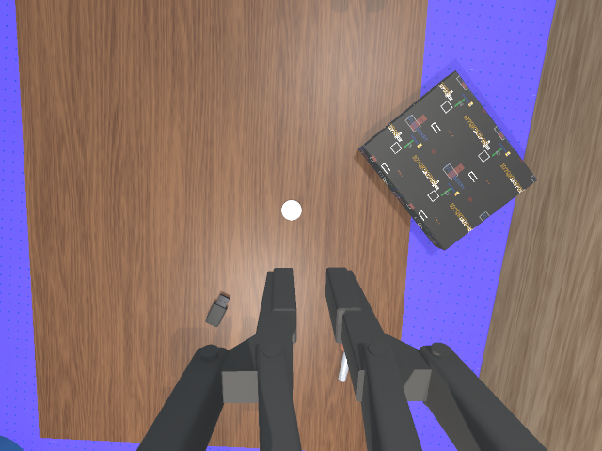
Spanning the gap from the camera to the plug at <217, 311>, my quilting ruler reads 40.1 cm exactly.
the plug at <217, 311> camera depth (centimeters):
40.1
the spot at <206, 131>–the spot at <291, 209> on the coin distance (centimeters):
12.6
